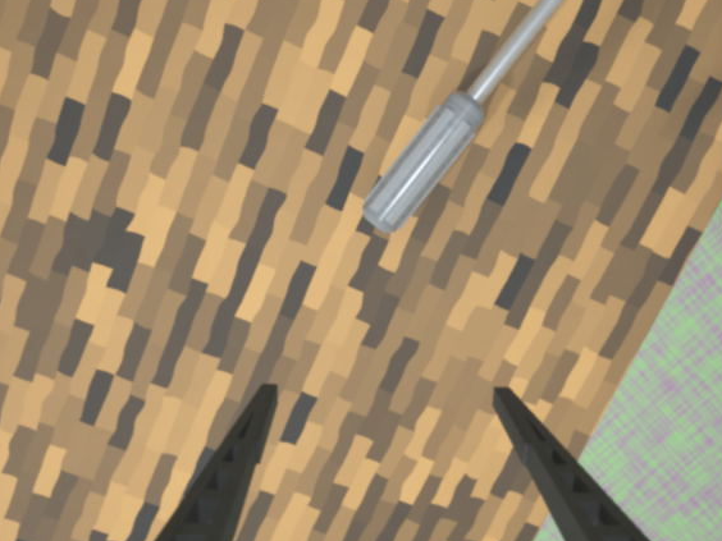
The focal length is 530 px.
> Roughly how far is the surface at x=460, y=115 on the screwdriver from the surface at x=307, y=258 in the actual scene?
A straight line from the surface at x=460, y=115 on the screwdriver to the surface at x=307, y=258 would be 9.1 centimeters long.
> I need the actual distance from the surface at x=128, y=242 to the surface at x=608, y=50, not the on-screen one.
Between the surface at x=128, y=242 and the surface at x=608, y=50, the distance is 22.6 centimeters.
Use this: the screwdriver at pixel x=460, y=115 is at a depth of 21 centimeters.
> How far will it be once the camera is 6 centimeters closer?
It works out to 15 centimeters.
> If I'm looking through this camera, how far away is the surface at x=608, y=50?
Measured from the camera, the surface at x=608, y=50 is 22.4 centimeters away.
